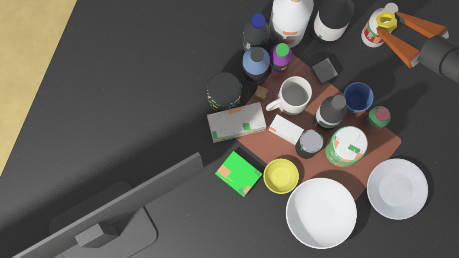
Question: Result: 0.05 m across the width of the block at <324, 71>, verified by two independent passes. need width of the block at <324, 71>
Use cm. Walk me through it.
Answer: Real size ≈ 5.0 cm (as stated)
Answer: 5.0 cm
